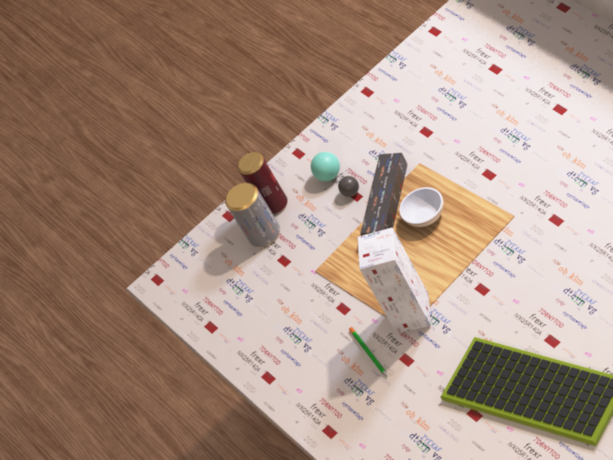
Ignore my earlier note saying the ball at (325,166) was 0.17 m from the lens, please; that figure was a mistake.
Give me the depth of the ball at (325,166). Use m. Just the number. 3.88
